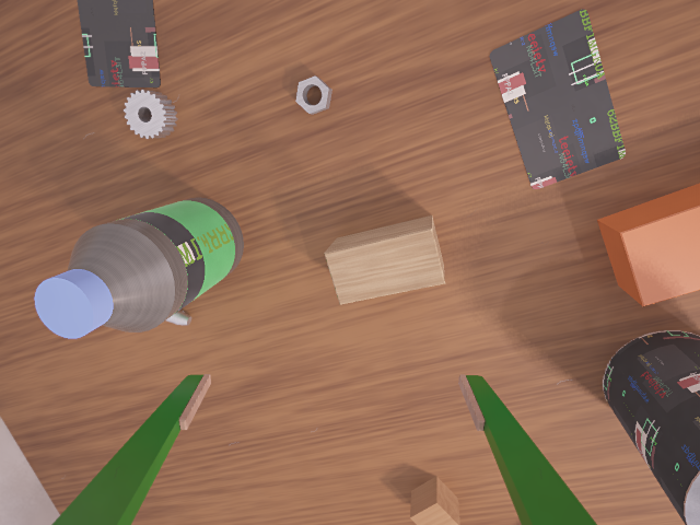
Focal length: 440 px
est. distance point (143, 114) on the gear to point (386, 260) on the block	0.19 m
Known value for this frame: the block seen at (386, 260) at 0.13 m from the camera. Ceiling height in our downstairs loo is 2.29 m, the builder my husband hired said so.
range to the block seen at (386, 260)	0.13 m
